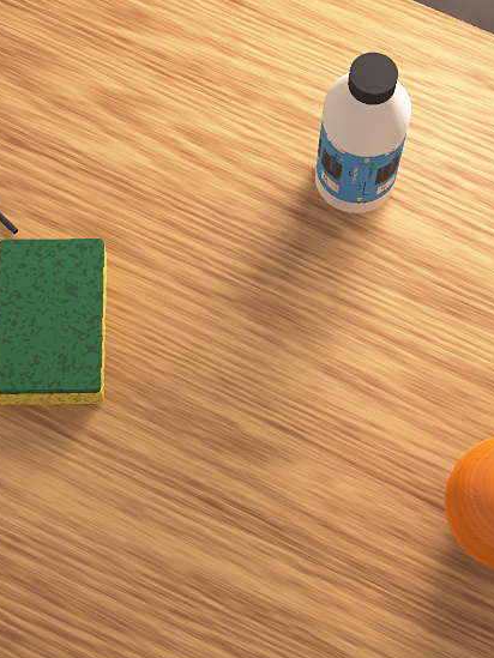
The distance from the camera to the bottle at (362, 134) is 88.4 cm.
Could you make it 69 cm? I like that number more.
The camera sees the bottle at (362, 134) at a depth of 88.4 cm.
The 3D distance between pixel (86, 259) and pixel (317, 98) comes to 21.3 cm.
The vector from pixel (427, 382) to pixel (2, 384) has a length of 27.7 cm.
